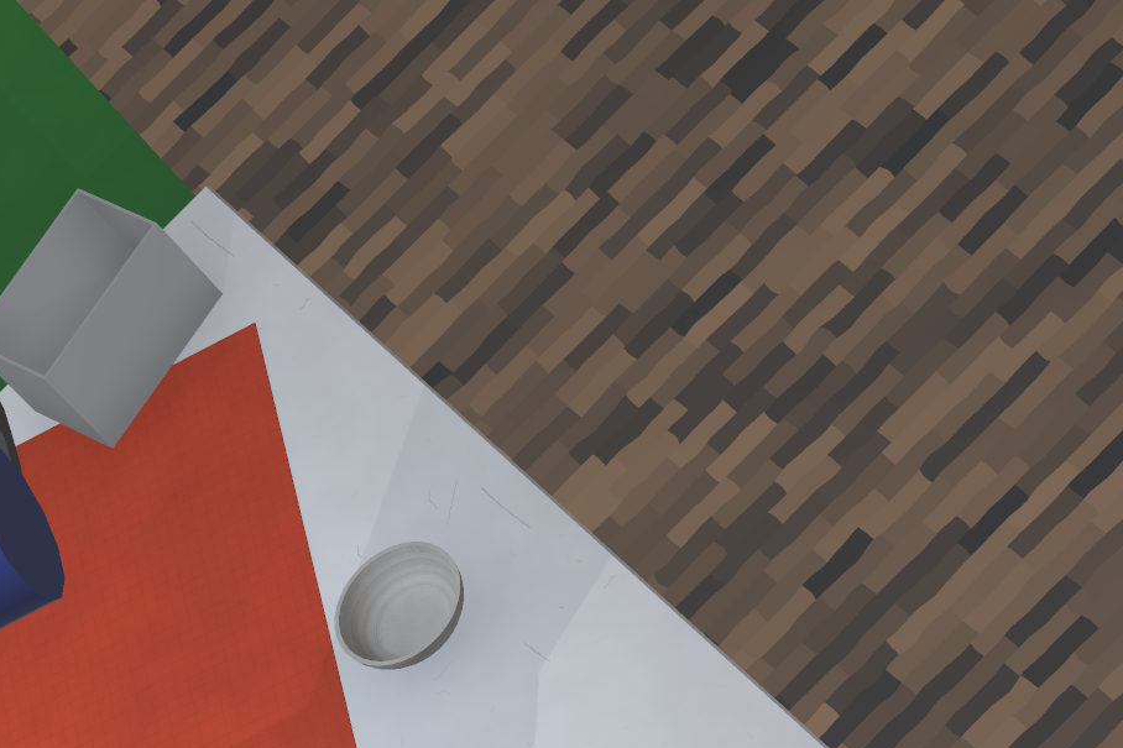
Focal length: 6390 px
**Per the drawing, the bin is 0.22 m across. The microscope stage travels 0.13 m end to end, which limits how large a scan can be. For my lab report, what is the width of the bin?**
0.22 m

